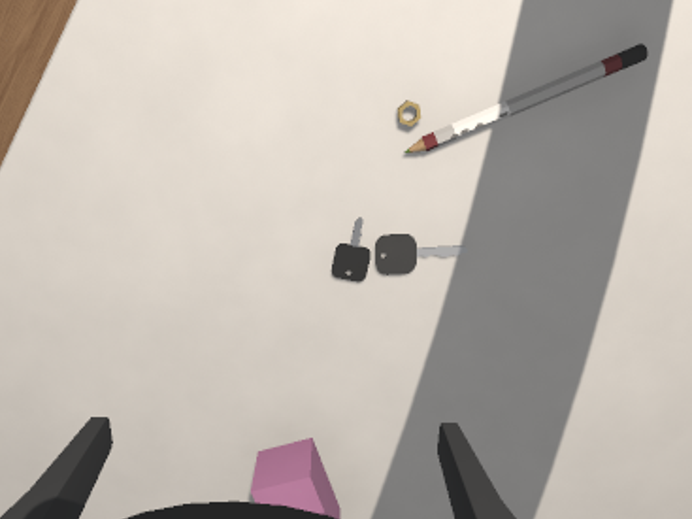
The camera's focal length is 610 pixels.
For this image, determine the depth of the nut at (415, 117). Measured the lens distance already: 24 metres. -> 24 metres can't be right. It looks like about 0.383 metres.
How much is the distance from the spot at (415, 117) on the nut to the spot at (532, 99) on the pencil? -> 0.068 metres.
